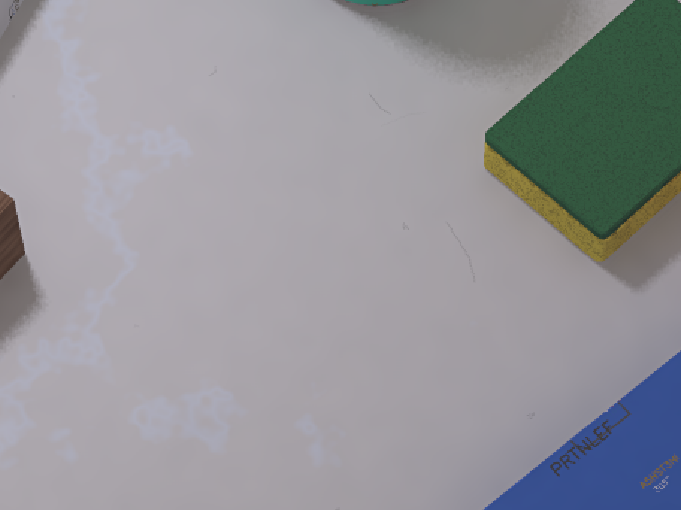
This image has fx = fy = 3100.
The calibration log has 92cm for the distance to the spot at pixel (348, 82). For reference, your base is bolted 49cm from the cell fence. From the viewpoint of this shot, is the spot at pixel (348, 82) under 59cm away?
no
